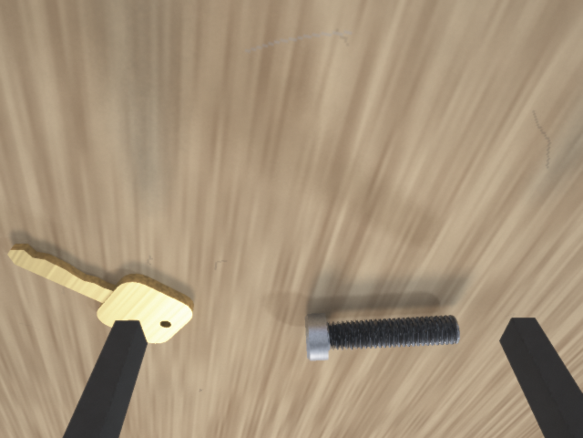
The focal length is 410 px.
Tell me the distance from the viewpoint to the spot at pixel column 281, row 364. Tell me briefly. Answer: Looks like 0.166 m.
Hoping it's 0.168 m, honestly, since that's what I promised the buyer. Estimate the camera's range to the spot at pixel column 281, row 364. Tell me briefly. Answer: I'd say 0.166 m.
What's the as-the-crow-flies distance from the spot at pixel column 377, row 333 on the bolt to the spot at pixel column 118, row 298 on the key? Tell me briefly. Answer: roughly 0.085 m
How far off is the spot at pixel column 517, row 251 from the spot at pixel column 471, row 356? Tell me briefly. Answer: About 0.057 m apart.
